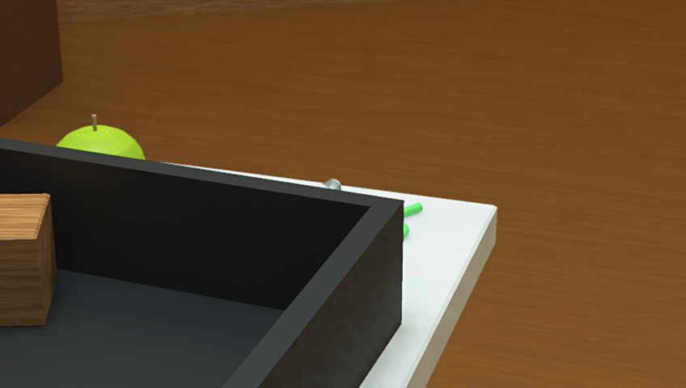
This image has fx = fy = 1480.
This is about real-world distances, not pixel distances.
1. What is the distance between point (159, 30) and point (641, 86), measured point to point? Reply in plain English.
That's roughly 134 cm.
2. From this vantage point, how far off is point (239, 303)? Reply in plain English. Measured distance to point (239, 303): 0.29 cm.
That 0.29 cm doesn't fit this picture. I'd estimate 83 cm.
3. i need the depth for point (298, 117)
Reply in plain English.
The camera is 354 cm from point (298, 117).
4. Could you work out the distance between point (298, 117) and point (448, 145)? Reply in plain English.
Roughly 39 cm.
